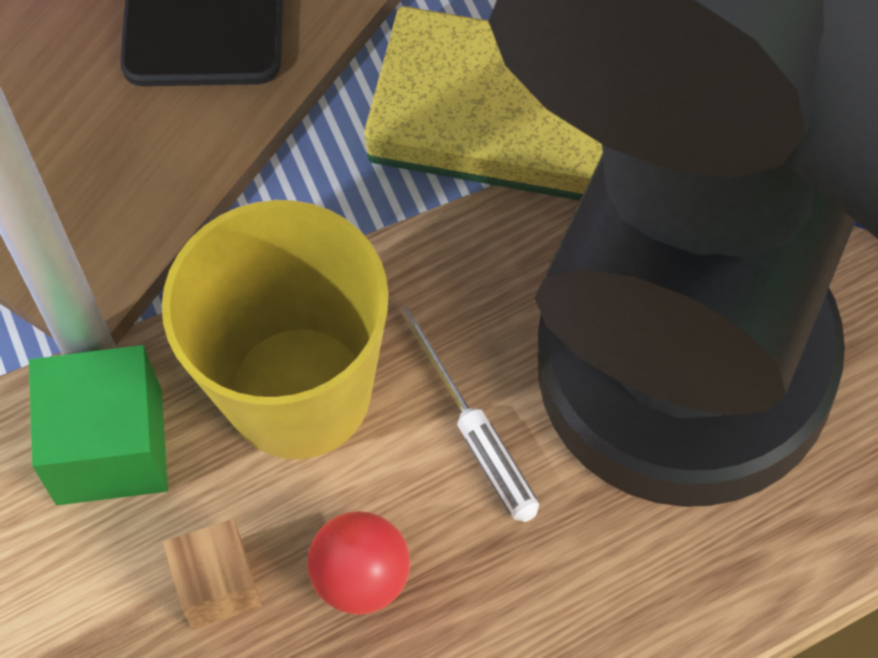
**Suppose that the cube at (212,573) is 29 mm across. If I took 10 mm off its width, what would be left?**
19 mm

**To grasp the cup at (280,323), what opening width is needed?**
Approximately 84 mm

